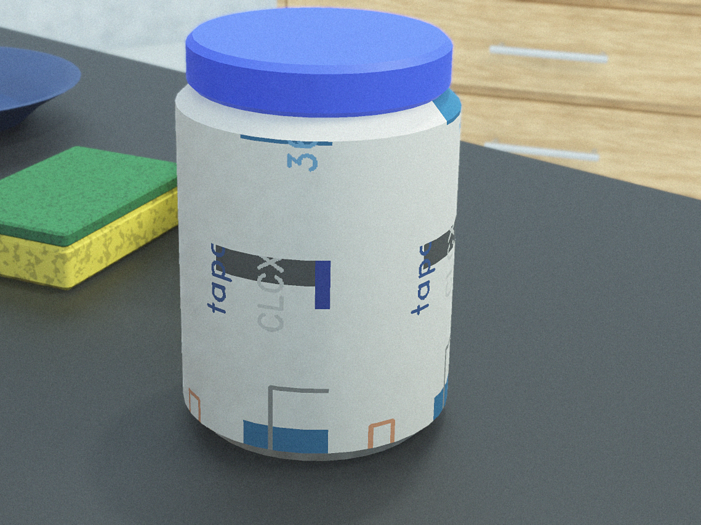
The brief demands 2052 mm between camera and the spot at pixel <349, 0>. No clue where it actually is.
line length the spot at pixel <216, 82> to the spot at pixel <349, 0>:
1687 mm
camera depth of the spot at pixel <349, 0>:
2057 mm
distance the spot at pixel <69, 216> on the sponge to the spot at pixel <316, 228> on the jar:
189 mm
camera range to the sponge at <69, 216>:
561 mm
